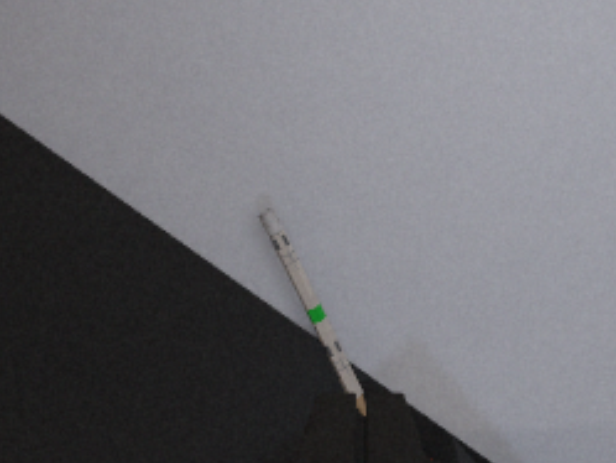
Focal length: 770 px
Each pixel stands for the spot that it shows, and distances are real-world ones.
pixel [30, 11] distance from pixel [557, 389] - 13 in.
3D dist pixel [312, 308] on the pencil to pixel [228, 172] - 3 in.
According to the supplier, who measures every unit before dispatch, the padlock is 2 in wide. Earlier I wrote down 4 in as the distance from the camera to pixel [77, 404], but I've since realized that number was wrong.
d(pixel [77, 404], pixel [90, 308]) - 2 in.
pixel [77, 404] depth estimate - 17 in.
